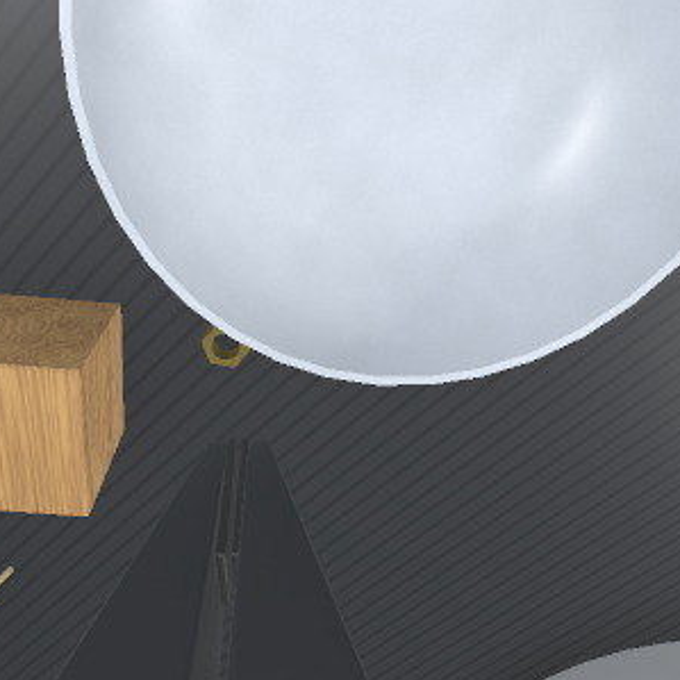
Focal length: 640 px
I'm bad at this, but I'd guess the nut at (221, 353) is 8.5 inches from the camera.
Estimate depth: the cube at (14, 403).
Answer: 7.4 inches
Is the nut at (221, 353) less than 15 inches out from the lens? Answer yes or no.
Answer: yes
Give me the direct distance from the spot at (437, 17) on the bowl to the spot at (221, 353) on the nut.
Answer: 5.3 inches
